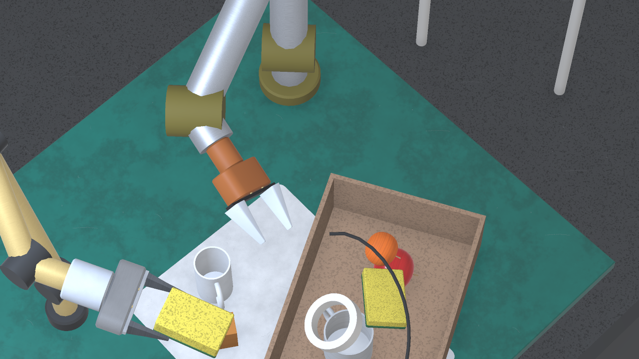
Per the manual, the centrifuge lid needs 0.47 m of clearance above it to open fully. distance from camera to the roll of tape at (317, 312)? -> About 3.2 m
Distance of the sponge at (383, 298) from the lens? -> About 3.2 m
